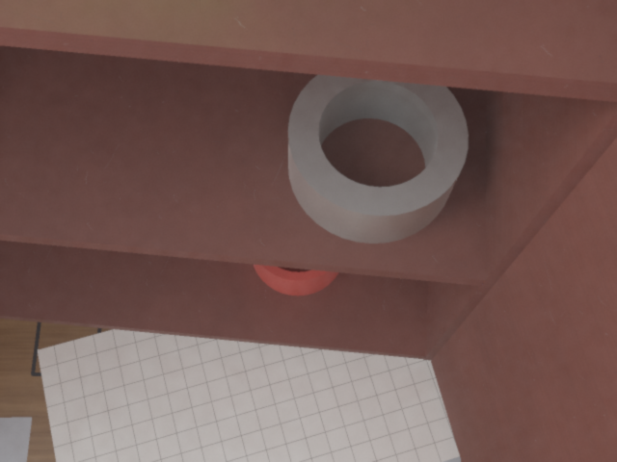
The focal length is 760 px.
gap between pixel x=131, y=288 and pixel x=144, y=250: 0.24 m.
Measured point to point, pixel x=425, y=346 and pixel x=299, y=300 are 0.13 m apart.
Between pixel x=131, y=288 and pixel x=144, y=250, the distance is 0.24 m.
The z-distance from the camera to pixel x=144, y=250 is 0.51 m.
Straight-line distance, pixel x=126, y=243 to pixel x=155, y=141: 0.08 m.
